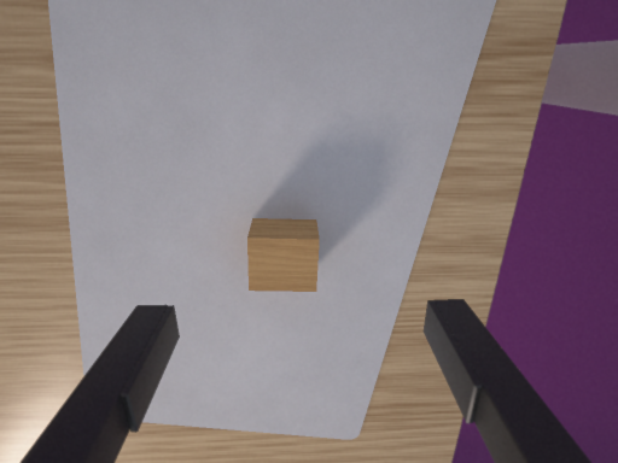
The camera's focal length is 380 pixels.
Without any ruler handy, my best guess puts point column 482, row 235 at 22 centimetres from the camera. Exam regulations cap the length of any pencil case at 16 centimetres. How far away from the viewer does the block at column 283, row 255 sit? 26 centimetres
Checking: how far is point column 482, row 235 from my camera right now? 30 centimetres
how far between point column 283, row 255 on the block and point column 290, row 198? 4.6 centimetres
